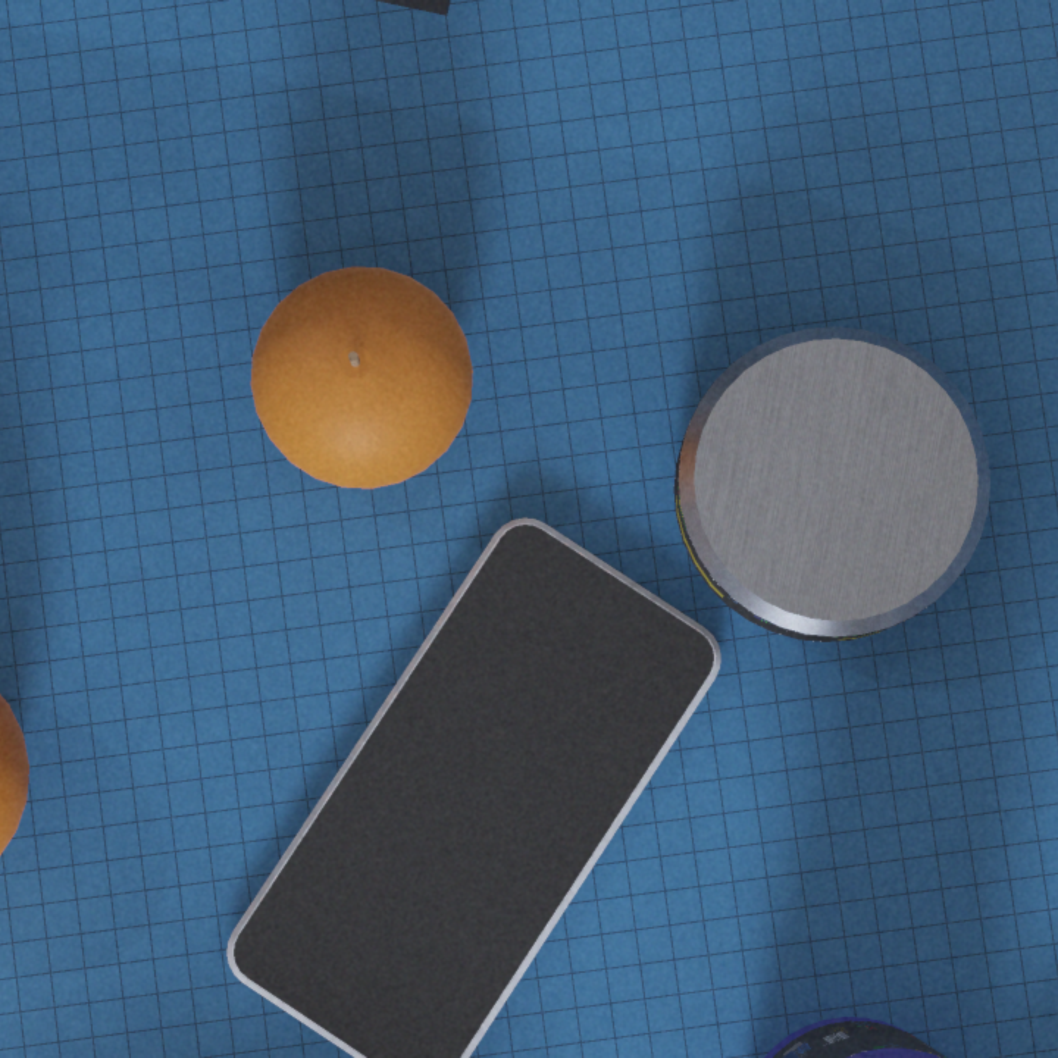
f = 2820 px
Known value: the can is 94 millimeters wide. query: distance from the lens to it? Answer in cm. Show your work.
Physical span = 9.4 cm (given)
Opposite edges: (718, 596), (943, 372)
Span in pixels = sqrt((943 - 718)**2 + (596 - 372)**2) = 317 px
Distance = focal length * physical span / span in pixels = 2820 * 9.4 / 317 = 83.6 cm
